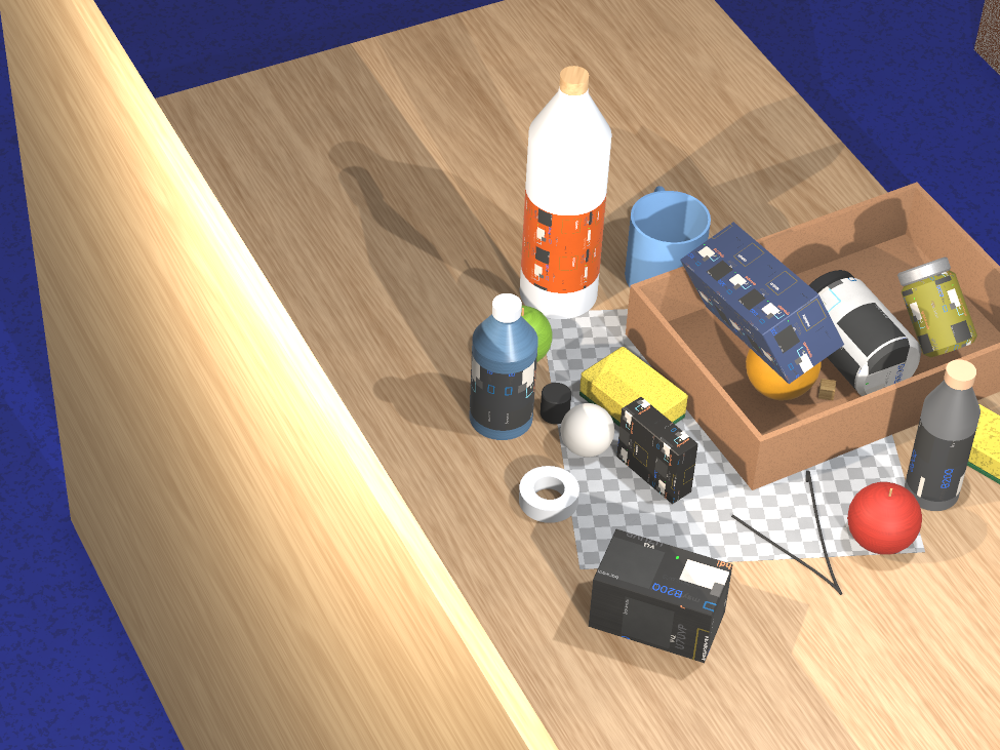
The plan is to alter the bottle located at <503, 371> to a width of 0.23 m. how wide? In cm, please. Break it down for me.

Distance ~ 254.0 cm
Edges: (471, 365), (535, 368)
Size in the image = sqrt((535 - 471)**2 + (368 - 365)**2) = 64 px
Focal length ~ 2450 px
True size = distance * size in the image / focal length = 254.0 * 64 / 2450 = 6.6 cm
